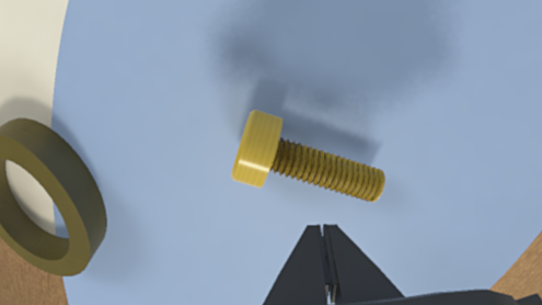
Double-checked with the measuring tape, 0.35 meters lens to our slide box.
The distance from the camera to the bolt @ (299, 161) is 0.12 meters.
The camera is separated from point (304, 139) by 0.14 meters.
